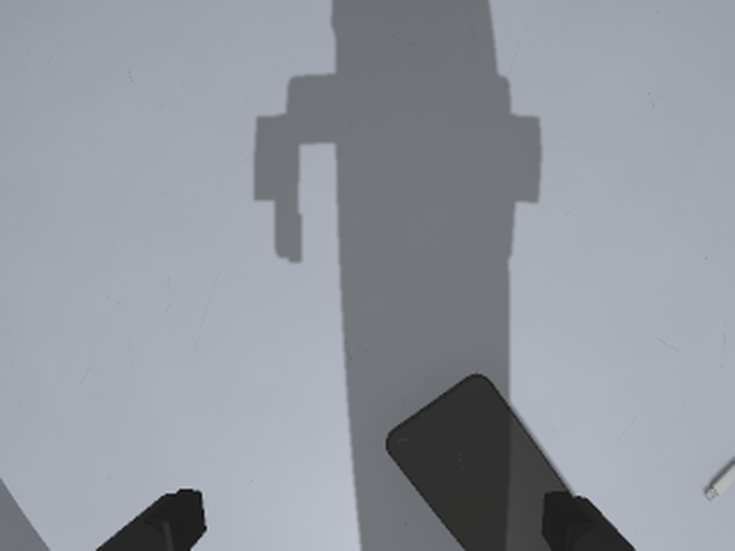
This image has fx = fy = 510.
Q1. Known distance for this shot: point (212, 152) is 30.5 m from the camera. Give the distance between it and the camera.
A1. I think there's been a mix-up: it looks like 30.5cm, not 30.5 m.

